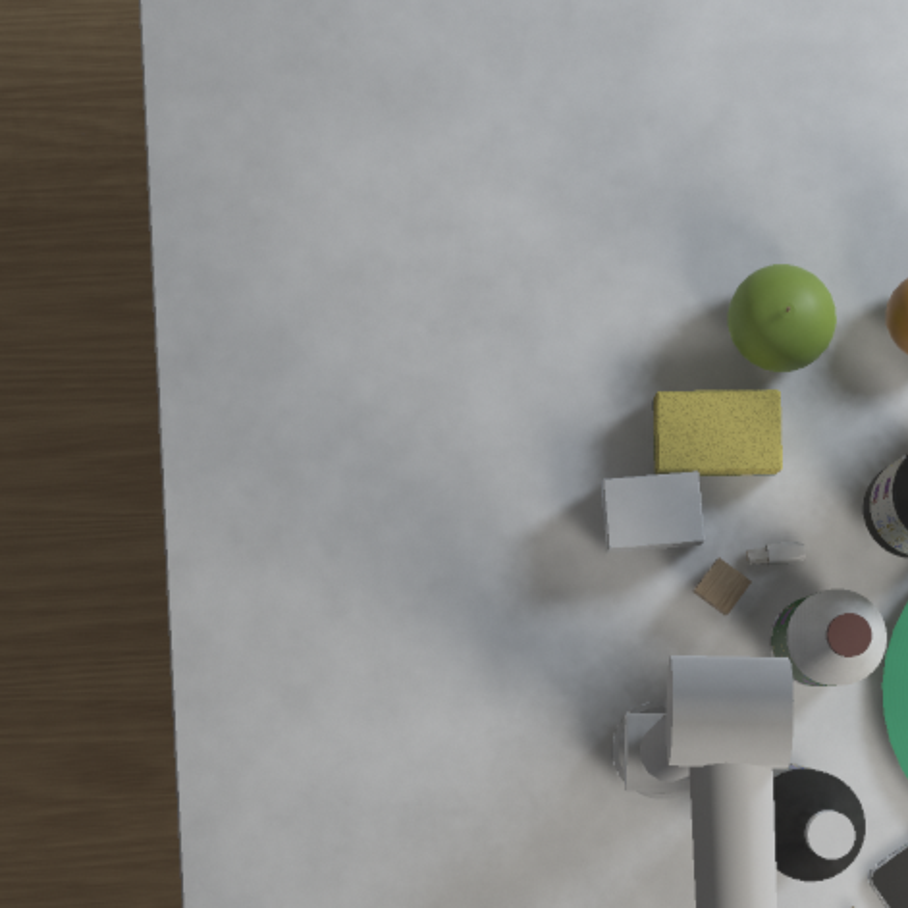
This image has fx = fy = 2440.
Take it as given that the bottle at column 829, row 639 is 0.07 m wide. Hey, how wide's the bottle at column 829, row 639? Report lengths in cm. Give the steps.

Real size ≈ 7.0 cm (from the question)
No estimate is needed, so the answer is 7.0 cm.
